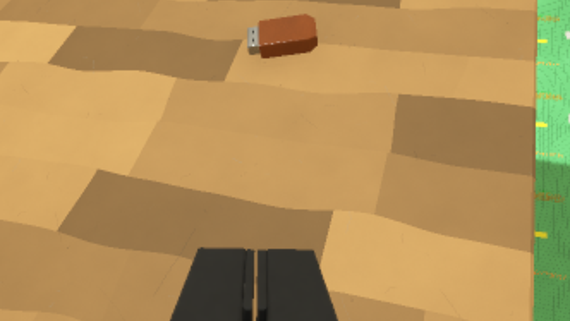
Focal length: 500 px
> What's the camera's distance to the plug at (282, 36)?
about 34.7 centimetres
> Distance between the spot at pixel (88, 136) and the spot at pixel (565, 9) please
about 144.4 centimetres
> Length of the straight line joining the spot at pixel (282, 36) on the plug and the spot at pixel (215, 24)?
about 6.8 centimetres
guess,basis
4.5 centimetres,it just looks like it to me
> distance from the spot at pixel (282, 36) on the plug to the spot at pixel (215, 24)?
about 6.8 centimetres
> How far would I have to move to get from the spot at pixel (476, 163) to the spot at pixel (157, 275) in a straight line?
about 18.1 centimetres
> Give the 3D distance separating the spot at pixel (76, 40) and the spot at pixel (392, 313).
about 32.2 centimetres
